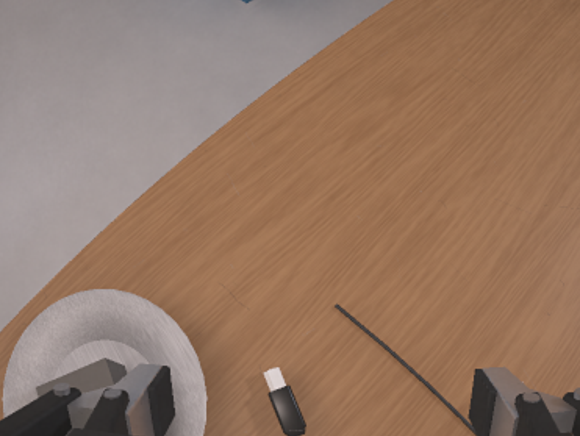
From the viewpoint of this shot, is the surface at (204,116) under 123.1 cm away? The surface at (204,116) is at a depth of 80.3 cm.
Yes.
